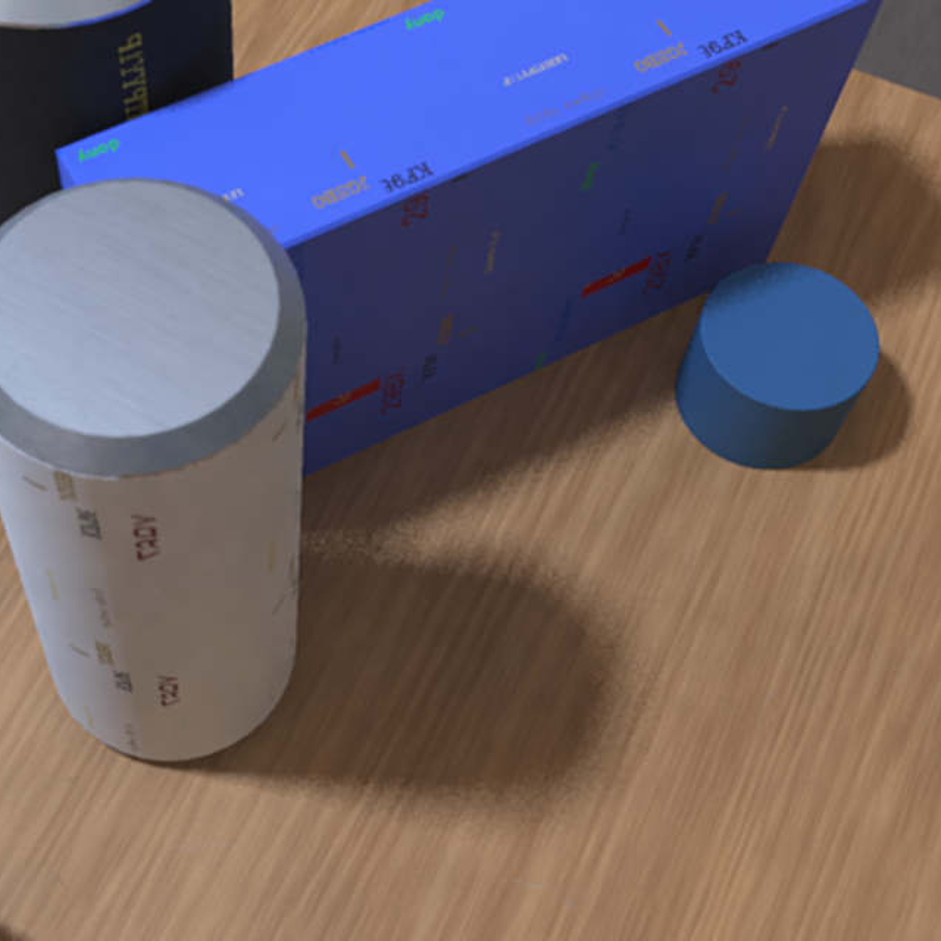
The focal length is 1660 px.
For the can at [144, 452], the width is 5.1 cm.
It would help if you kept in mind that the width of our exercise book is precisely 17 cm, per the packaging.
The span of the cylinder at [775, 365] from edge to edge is 3.8 cm.
